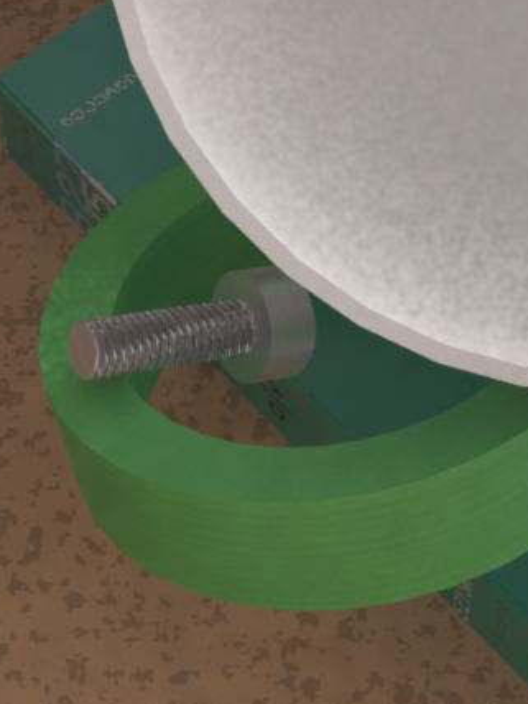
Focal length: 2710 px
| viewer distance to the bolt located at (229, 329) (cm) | 44.9 |
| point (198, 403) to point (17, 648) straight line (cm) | 6 |
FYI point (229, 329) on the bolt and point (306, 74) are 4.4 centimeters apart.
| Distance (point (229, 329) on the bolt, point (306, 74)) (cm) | 4.4 |
